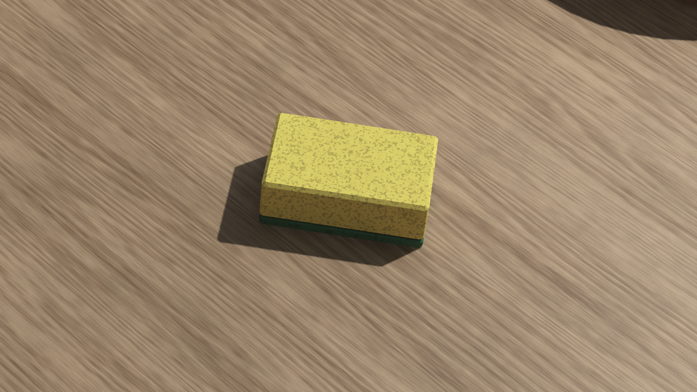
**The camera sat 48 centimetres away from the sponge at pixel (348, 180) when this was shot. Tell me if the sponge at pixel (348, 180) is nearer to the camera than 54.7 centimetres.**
Yes

